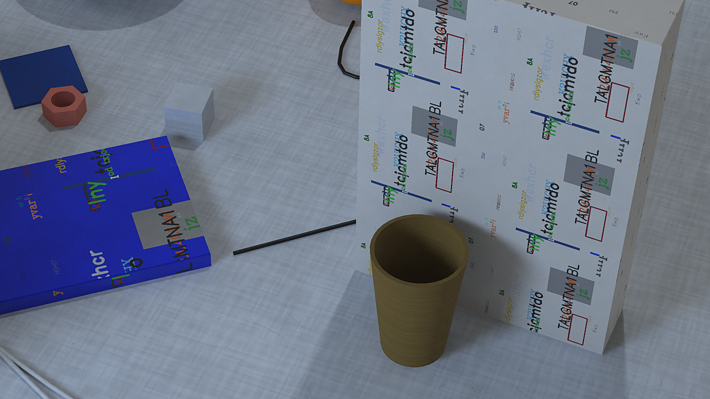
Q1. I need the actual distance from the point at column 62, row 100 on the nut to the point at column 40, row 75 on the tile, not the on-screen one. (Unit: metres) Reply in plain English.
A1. My estimate is 0.044m.

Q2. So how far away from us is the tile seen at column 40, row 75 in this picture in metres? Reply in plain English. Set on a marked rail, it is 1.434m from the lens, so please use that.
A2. It's 1.434m away.

